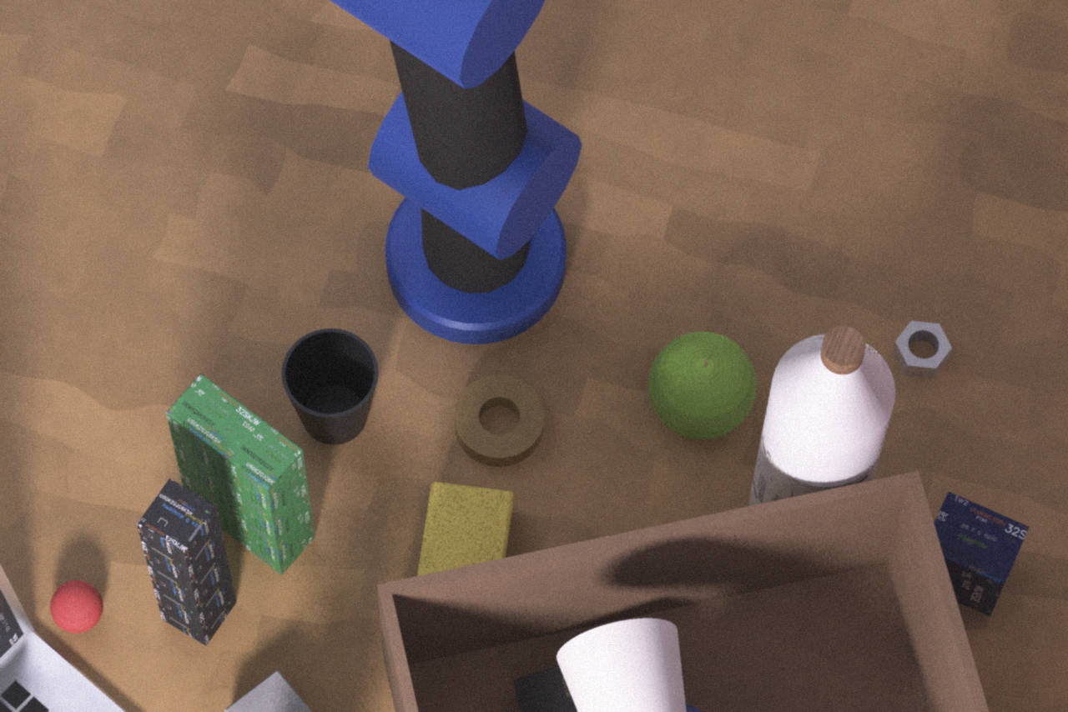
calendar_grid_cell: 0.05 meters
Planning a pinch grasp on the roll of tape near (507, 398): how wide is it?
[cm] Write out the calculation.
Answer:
Distance ≈ 266.3 cm
Edges: (454, 420), (543, 420)
Size in pixels = 543 - 454 = 89 px
Focal length ≈ 3440 px
Physical size = distance × size in pixels / focal length = 266.3 × 89 / 3440 = 6.9 cm
